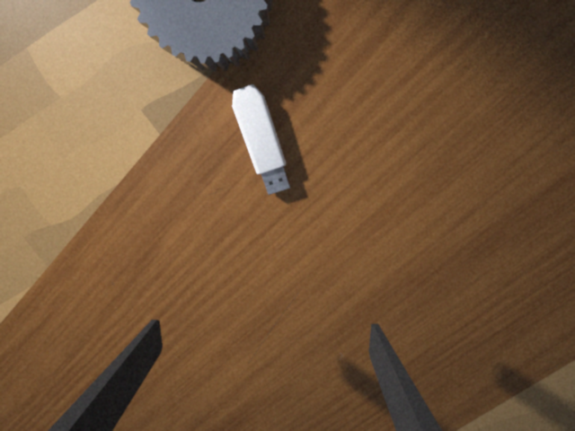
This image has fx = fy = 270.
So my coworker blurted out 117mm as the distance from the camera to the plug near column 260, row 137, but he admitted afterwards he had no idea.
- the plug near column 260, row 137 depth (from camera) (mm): 133
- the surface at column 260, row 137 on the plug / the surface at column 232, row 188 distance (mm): 33
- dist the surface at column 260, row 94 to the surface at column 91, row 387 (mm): 123
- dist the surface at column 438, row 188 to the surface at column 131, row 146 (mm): 165
